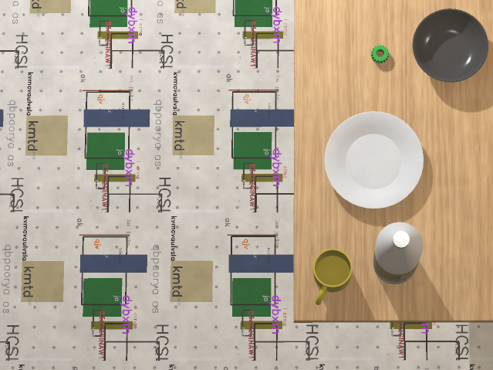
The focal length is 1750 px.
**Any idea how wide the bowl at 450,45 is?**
around 15 centimeters

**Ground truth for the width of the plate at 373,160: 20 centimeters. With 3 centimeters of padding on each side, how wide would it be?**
26 centimeters

